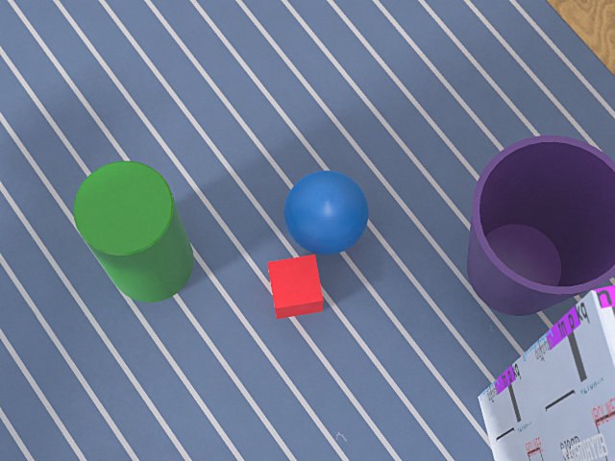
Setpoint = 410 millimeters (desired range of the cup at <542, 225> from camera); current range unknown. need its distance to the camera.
Roughly 498 millimeters.

